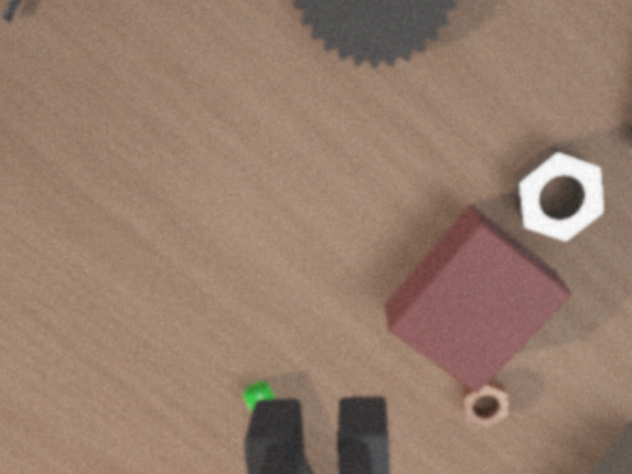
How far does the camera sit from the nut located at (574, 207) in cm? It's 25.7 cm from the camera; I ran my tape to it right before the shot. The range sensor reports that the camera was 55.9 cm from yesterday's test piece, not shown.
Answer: The camera is 25.7 cm from the nut located at (574, 207).
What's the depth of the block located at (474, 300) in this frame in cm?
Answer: That's 25 cm.
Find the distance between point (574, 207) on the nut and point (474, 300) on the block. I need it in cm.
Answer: Straight line: 4.7 cm.
